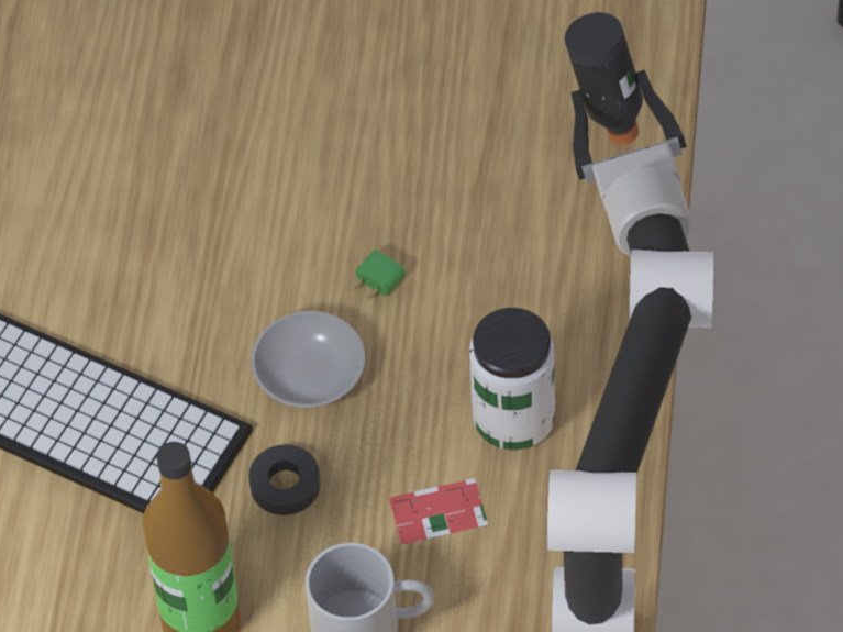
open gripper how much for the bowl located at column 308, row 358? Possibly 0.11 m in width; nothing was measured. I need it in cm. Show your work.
Distance ~ 390.3 cm
Endpoints: (252, 359), (364, 359)
Size in pixels = 364 - 252 = 112 px
Focal length ~ 3950 px
Real size = distance * size in pixels / focal length = 390.3 * 112 / 3950 = 11.1 cm
